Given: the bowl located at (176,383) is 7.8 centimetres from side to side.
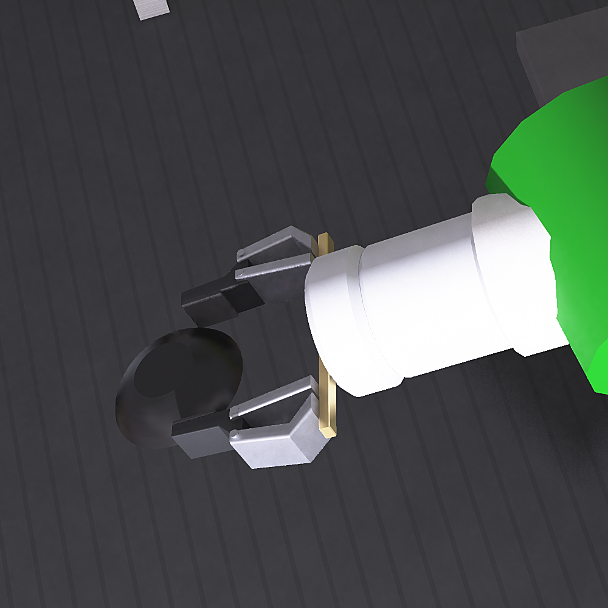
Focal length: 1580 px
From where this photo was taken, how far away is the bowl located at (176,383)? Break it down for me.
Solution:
Real size = 7.8 cm (from the question)
Edges: (118, 426), (235, 342)
Apparent size = √((235 - 118)² + (426 - 342)²) = 144 px
Depth = focal length · real size / apparent size = 1580 · 7.8 / 144 = 85.6 cm
